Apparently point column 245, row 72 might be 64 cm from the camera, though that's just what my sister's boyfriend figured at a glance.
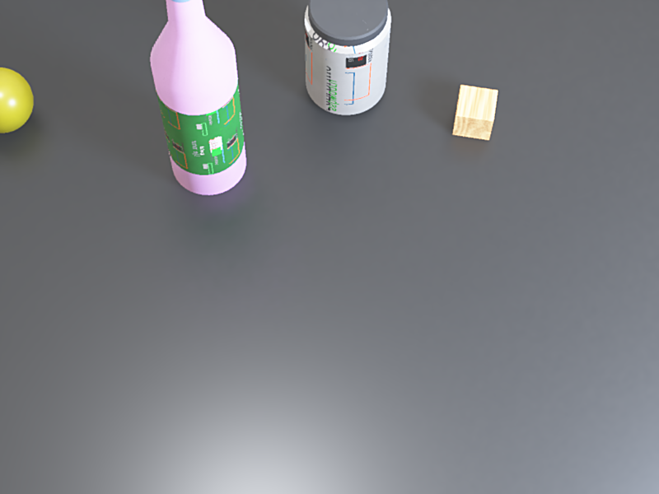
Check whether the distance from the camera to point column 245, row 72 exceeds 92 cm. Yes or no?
Yes
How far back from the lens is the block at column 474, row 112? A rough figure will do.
127 cm
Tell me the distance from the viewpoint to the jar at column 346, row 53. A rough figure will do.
121 cm
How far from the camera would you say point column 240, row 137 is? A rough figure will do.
122 cm
